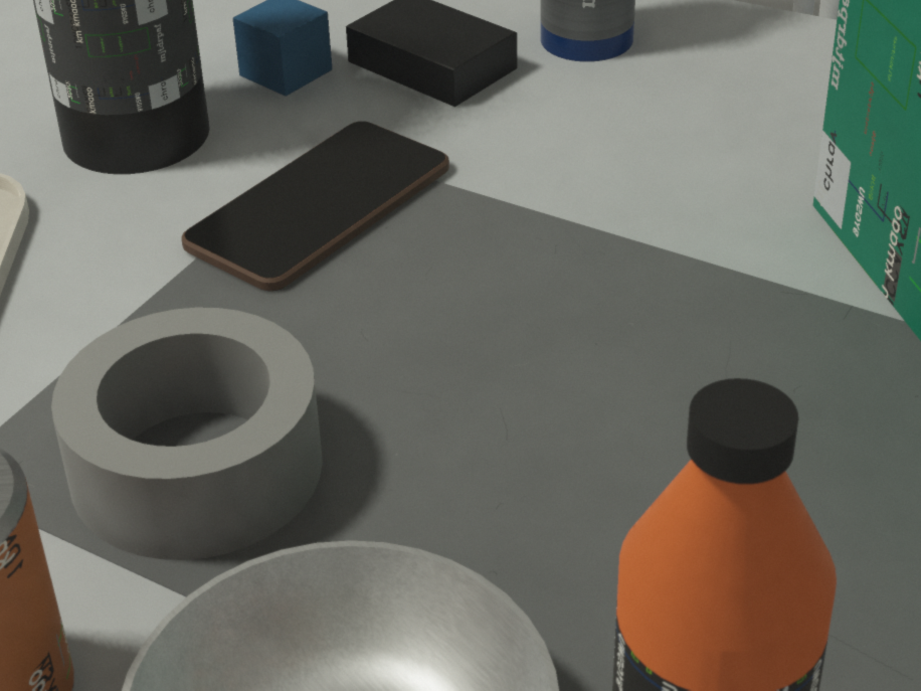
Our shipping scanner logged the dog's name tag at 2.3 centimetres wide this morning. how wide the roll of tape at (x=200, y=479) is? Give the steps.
Depth: about 70.8 cm
Endpoints: (59, 446), (317, 420)
Size in pixels = sqrt((317 - 59)^2 + (446 - 420)^2) = 259 px
Focal length: about 1650 px
Actual size = depth * size in pixels / focal length = 70.8 * 259 / 1650 = 11.1 cm
